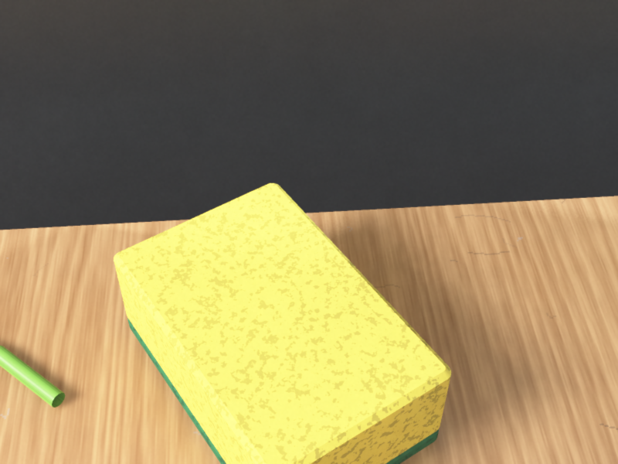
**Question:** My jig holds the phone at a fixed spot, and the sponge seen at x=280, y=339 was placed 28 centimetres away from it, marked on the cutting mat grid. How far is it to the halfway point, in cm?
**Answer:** 14 centimeters

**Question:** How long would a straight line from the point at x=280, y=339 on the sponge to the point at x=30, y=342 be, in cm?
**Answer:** 10.6 centimeters

